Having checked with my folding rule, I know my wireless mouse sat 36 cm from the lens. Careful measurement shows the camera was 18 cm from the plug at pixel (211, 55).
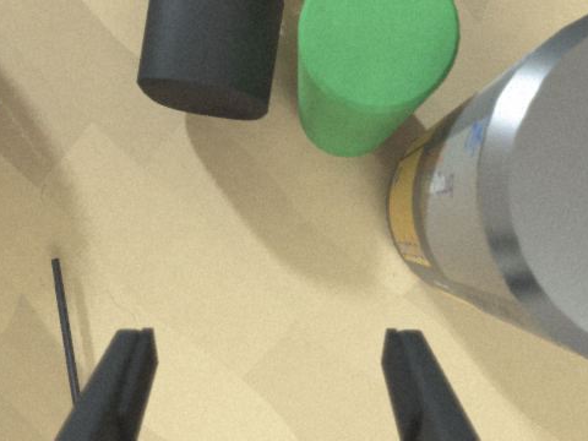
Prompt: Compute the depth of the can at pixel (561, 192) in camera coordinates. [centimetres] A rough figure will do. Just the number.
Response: 10

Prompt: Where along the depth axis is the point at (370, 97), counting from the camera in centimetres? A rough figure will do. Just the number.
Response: 14

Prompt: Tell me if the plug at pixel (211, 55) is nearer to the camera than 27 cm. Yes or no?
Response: yes

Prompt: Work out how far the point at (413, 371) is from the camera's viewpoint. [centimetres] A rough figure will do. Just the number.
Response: 10

